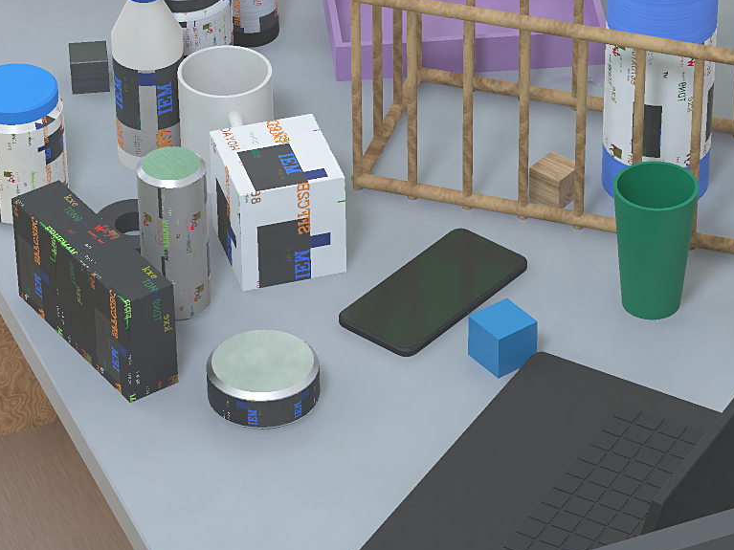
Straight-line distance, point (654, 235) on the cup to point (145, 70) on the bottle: 45 cm.
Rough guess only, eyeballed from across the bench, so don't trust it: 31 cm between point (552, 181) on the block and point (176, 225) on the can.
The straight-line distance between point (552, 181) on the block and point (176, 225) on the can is 34 cm.
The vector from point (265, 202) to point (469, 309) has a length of 18 cm.
